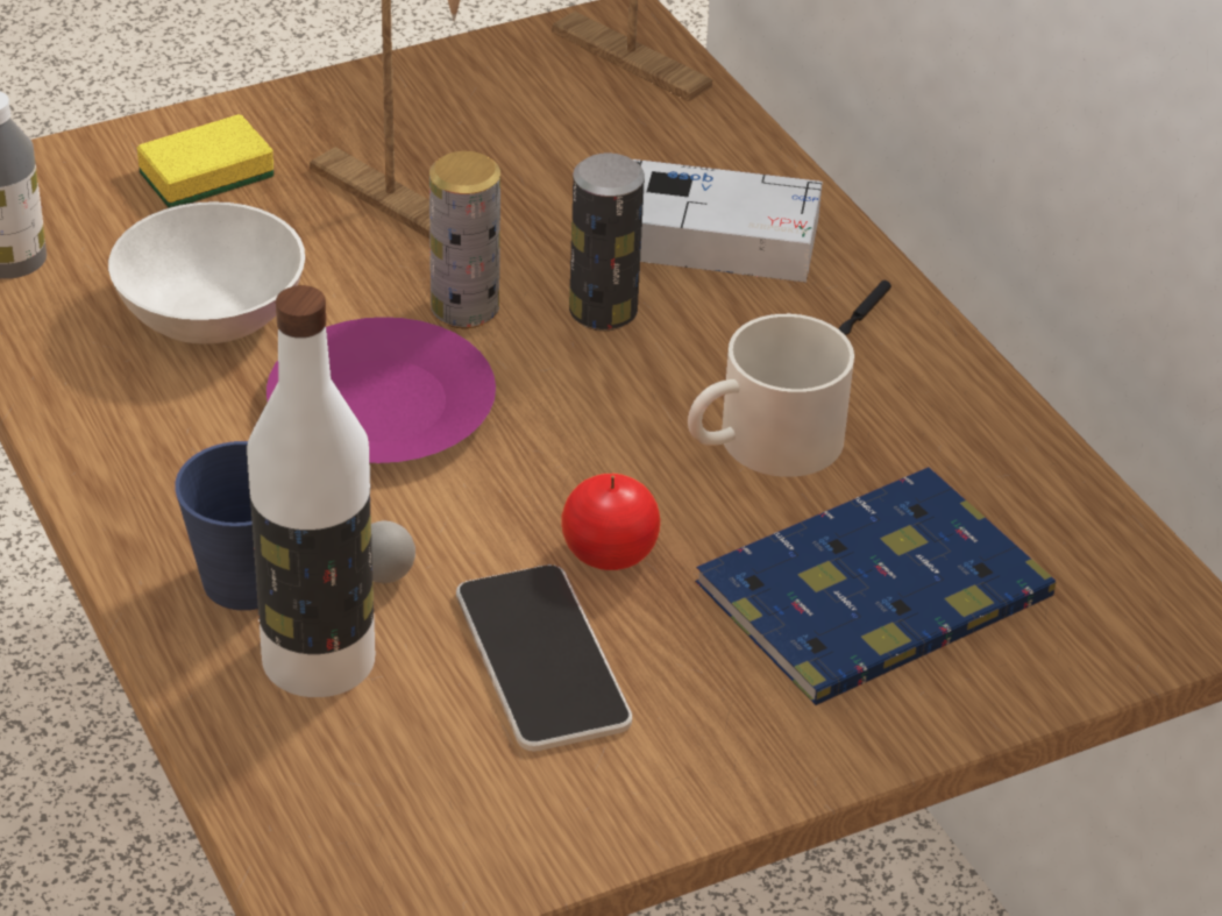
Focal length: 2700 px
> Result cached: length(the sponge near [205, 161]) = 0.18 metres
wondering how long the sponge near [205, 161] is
0.18 metres.
